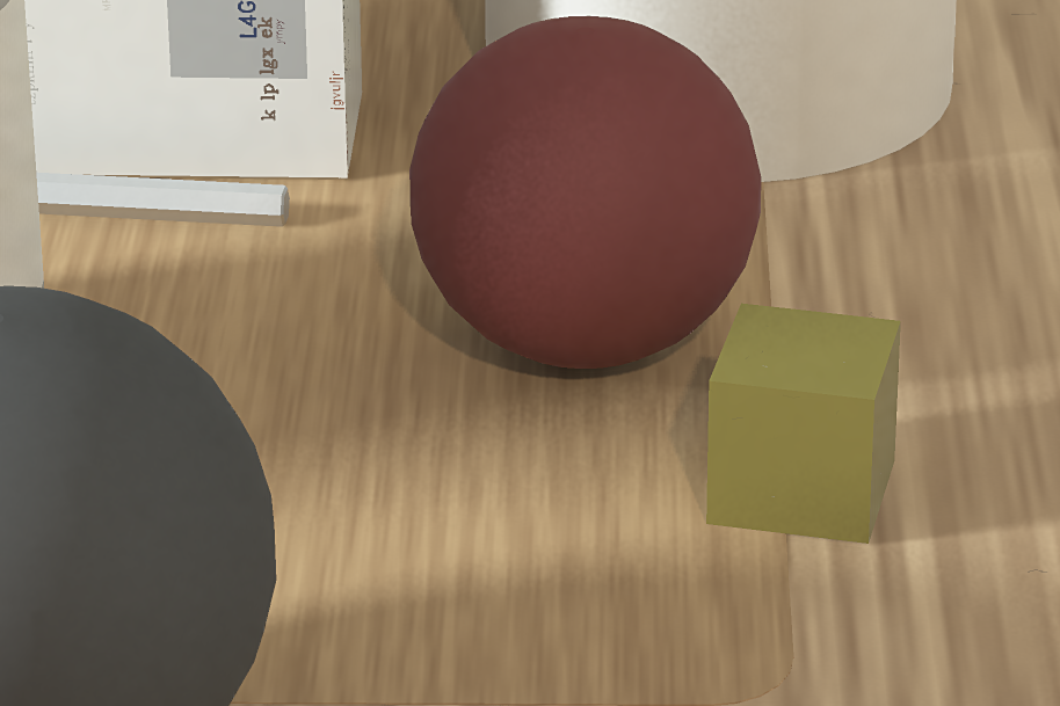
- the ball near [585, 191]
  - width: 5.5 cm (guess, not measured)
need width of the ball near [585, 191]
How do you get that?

Depth ≈ 61.5 cm
Edges: (461, 316), (709, 68)
Span in the image = √((709 - 461)² + (316 - 68)²) = 351 px
Focal length ≈ 3880 px
Real span = depth · span in the image / focal length = 61.5 · 351 / 3880 = 5.6 cm
